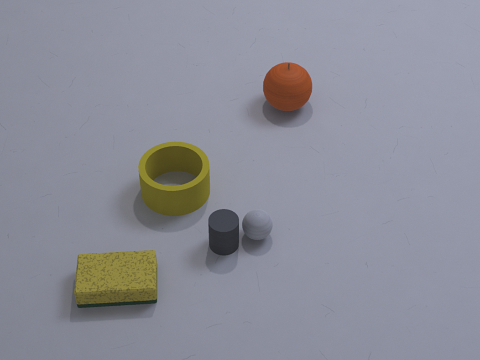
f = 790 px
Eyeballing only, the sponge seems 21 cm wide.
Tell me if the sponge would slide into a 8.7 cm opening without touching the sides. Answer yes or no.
yes
